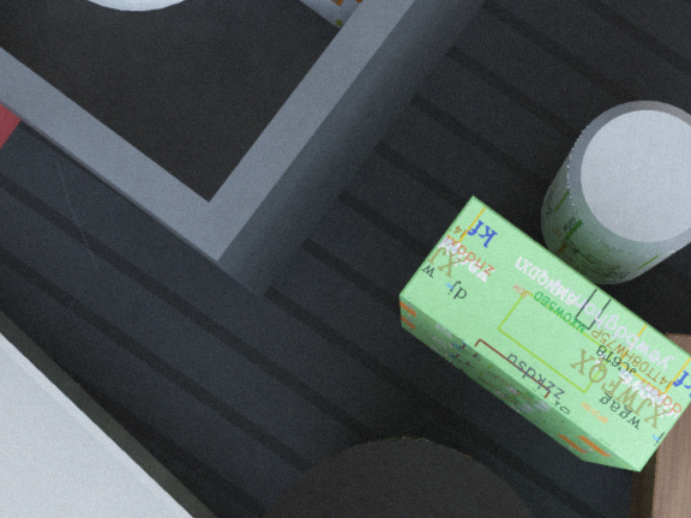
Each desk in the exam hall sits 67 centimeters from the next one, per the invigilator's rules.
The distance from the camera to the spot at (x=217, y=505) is 73.7 centimeters.
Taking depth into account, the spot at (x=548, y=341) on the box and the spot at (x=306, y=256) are 20.7 centimeters apart.
